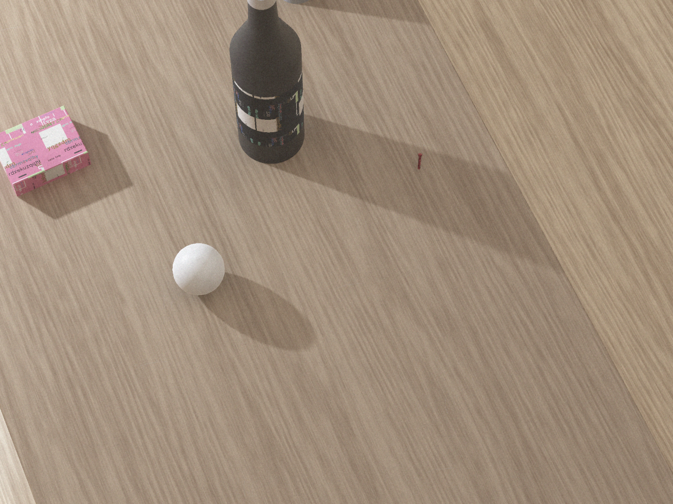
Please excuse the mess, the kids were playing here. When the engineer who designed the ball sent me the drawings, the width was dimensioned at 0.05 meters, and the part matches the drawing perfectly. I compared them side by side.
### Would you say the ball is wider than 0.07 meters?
No

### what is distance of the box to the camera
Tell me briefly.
The depth is 1.79 meters.

